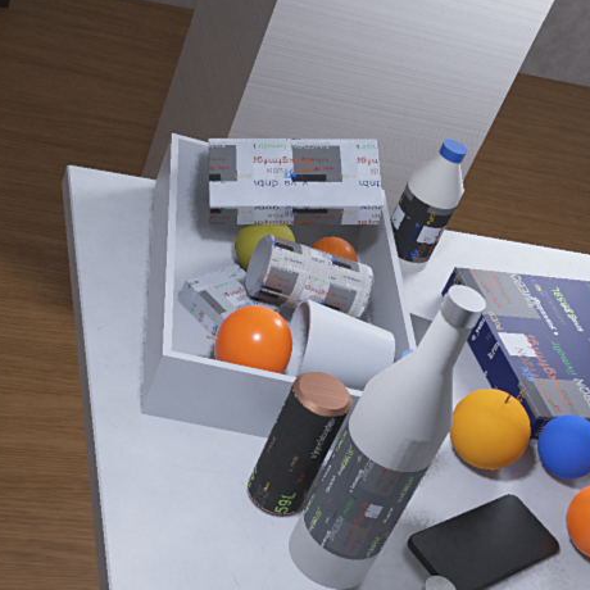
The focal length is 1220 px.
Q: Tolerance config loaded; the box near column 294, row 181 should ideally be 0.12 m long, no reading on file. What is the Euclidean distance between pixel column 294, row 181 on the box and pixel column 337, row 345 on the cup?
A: roughly 0.216 m
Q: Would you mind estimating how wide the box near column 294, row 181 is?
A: roughly 0.095 m
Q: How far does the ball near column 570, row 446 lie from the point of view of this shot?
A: roughly 1.236 m
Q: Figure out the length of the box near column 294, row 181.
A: roughly 0.183 m
